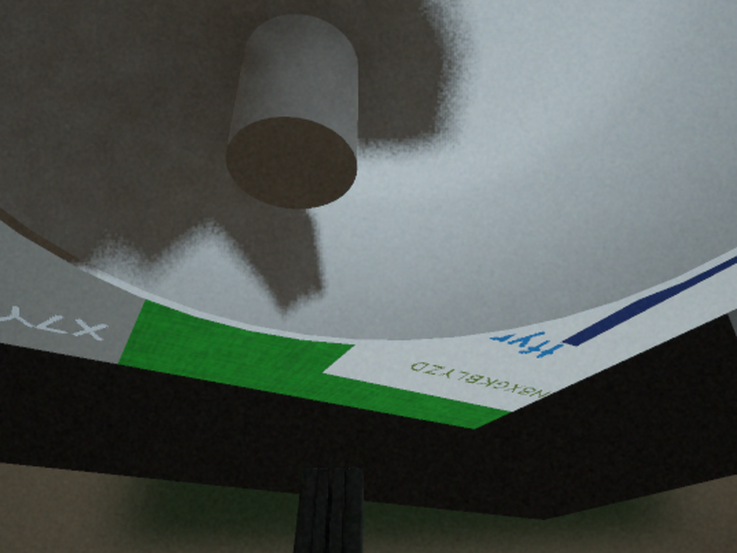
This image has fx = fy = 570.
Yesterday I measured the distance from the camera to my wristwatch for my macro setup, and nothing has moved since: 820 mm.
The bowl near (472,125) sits 124 mm from the camera.
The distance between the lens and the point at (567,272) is 136 mm.
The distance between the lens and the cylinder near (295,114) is 88 mm.
